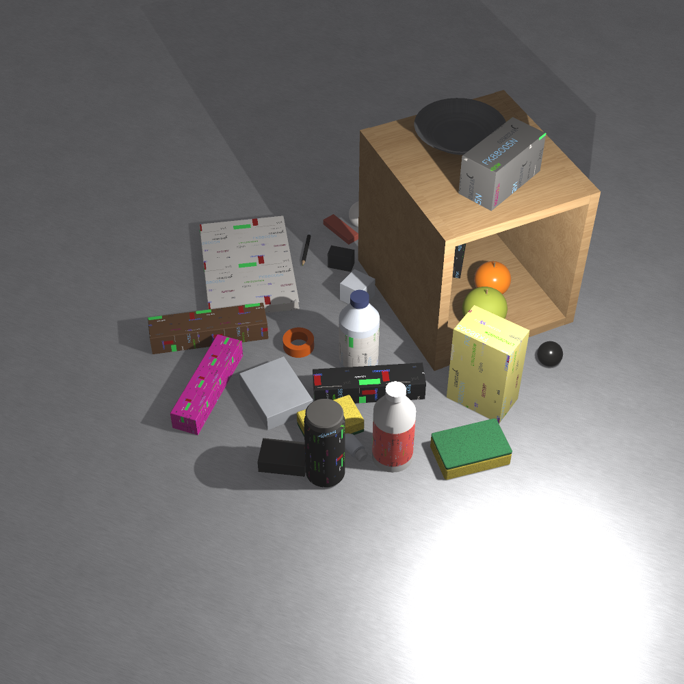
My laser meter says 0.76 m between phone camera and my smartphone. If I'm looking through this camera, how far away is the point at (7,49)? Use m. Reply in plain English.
Roughly 2.57 m from the viewpoint.
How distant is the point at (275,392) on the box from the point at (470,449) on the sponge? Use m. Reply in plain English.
Roughly 0.33 m.
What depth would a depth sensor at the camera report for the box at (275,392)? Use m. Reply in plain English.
About 1.85 m.
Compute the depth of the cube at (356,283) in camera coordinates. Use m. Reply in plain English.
The cube at (356,283) sits about 2 m away.
